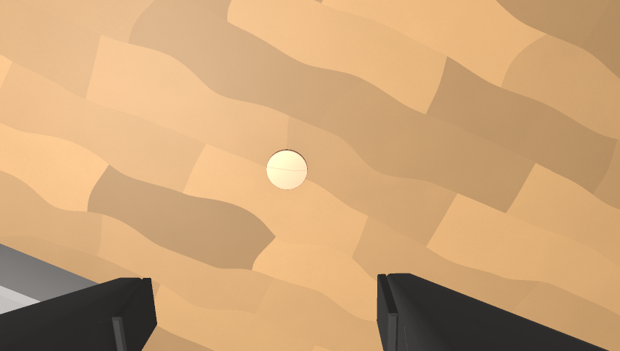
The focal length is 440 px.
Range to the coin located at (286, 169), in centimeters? 20.2 centimeters
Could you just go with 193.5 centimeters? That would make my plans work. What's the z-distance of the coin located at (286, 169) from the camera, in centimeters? 20.2 centimeters
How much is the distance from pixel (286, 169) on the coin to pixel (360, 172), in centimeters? 3.4 centimeters
